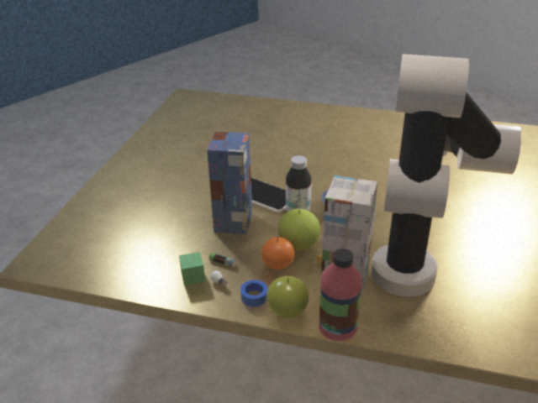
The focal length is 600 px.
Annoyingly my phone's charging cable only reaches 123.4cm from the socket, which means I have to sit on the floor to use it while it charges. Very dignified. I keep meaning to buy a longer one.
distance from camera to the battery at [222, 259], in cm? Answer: 111.6cm
